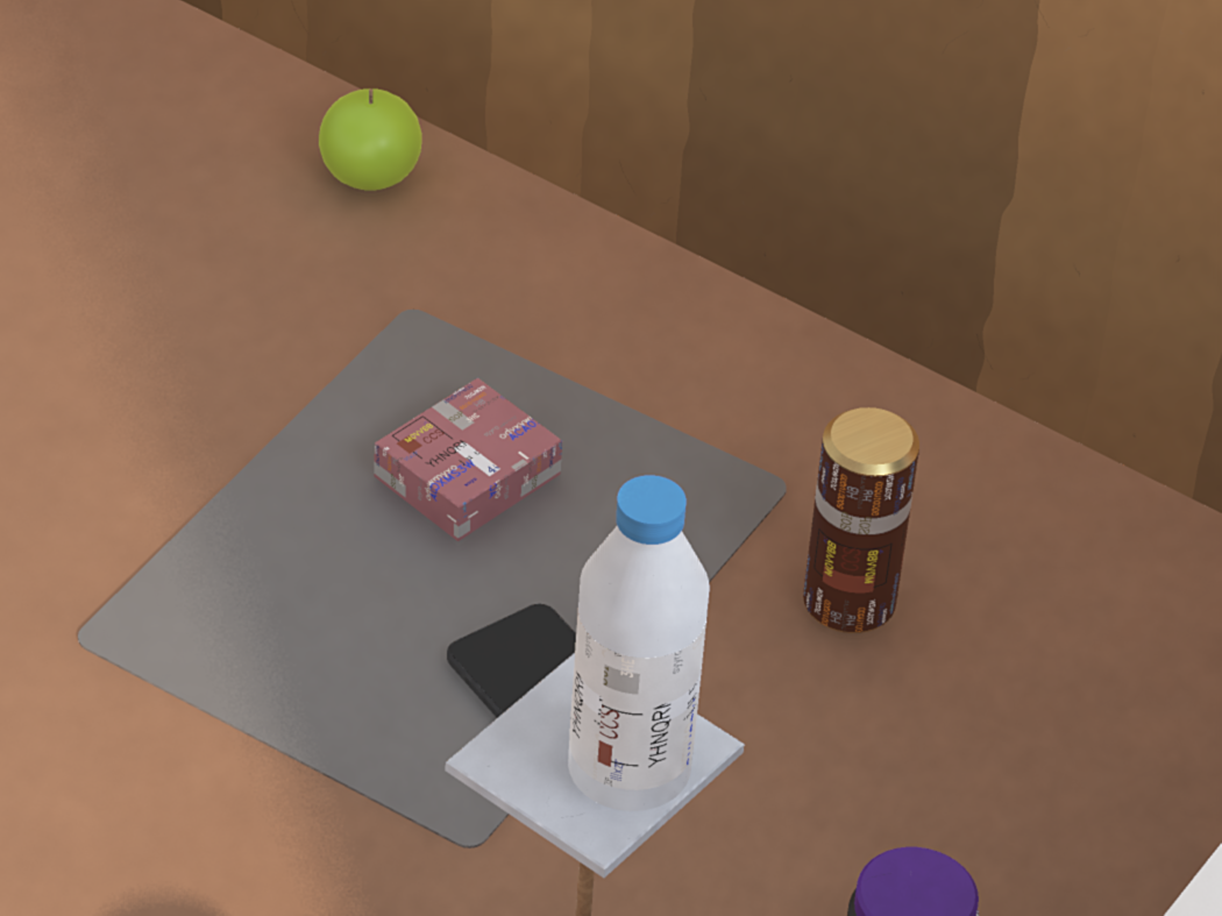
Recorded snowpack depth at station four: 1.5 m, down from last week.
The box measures 0.09 m across.
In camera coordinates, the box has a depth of 2.32 m.
